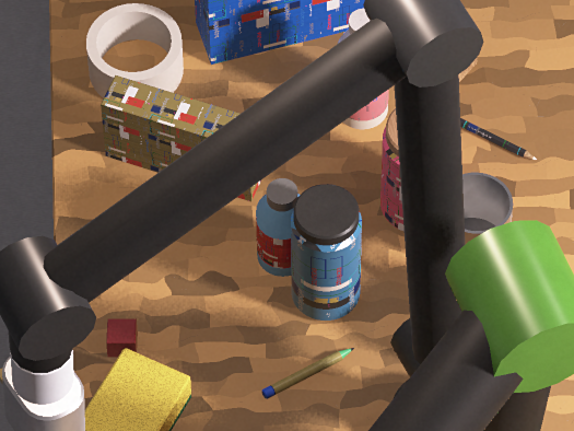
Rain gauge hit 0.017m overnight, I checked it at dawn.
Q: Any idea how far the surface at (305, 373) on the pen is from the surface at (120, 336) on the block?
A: I get 0.18m.
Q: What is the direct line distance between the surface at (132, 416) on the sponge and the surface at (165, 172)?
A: That's roughly 0.55m.
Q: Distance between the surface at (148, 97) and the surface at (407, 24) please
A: 0.73m
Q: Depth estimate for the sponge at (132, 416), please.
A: 2.99m or so.
